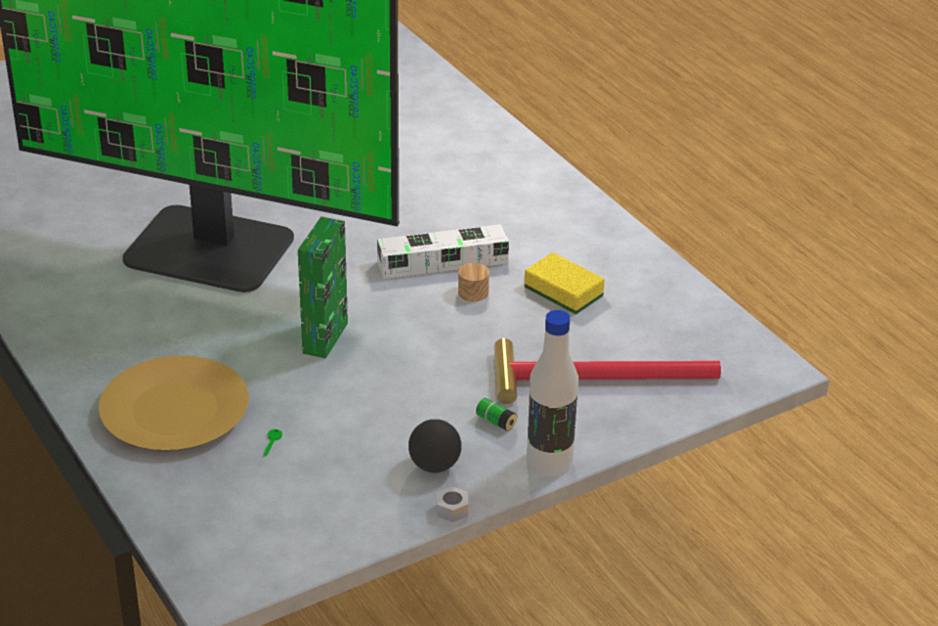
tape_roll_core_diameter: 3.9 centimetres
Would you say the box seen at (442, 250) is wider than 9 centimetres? No
